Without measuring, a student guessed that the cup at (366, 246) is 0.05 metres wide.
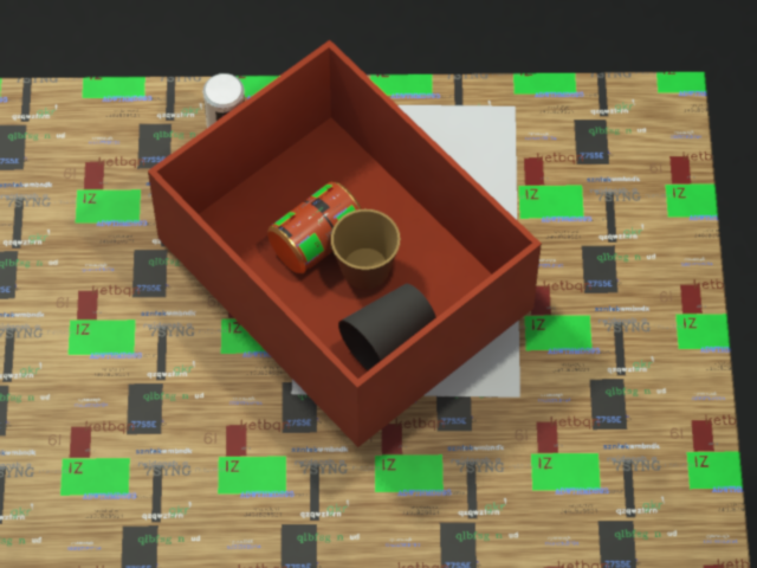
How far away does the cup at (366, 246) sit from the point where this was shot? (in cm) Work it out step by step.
True span ~ 8.4 cm
Edge pixels: (332, 249), (398, 249)
Apparent span = 398 - 332 = 66 px
Focal length ~ 2440 px
Depth = focal length * true span / apparent span = 2440 * 8.4 / 66 = 310.5 cm
